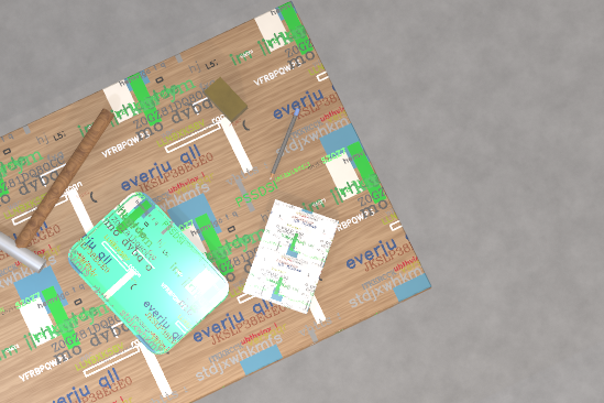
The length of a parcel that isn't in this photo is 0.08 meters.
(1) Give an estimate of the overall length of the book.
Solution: About 0.17 meters.
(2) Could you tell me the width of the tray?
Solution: About 0.26 meters.
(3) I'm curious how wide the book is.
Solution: About 0.12 meters.
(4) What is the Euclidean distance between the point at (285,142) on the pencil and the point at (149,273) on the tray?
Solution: About 0.34 meters.
